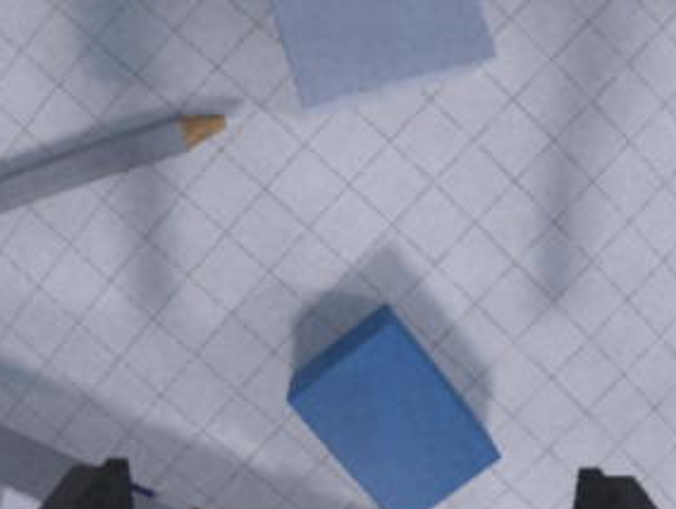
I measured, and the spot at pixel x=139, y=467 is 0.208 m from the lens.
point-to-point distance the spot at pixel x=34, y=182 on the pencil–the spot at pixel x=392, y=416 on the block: 0.112 m
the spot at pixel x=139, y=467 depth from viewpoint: 0.208 m
